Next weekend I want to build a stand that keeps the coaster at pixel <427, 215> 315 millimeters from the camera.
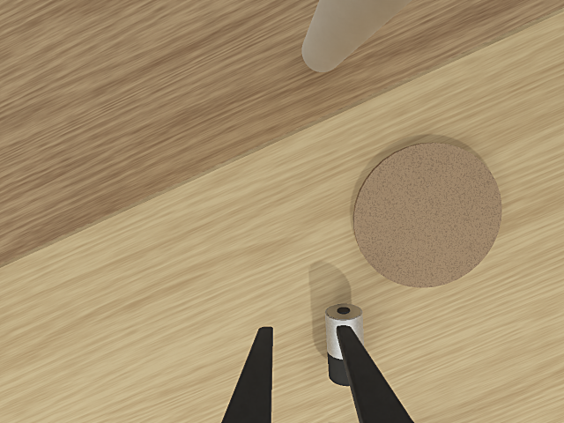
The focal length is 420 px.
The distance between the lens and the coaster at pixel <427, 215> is 288 millimeters.
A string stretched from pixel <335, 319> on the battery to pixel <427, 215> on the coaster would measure 95 millimeters.
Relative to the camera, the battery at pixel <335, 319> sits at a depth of 282 millimeters.
